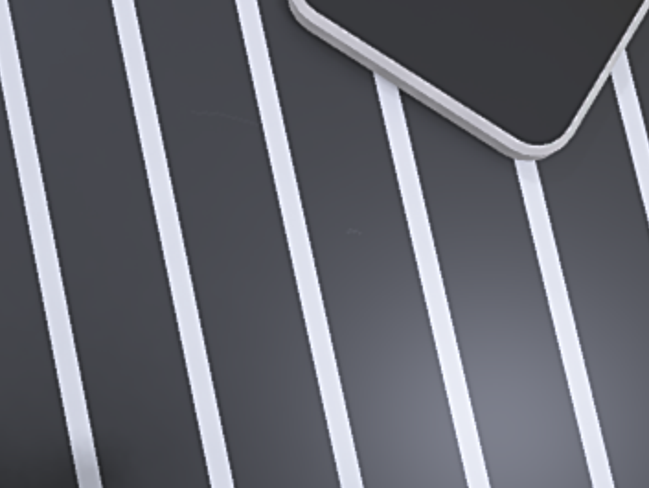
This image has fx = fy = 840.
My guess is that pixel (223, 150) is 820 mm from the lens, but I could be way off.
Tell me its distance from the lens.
Approx. 199 mm.
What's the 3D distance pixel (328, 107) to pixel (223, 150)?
Approx. 27 mm.
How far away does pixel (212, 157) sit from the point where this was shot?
Approx. 198 mm.
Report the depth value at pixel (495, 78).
Approx. 202 mm.
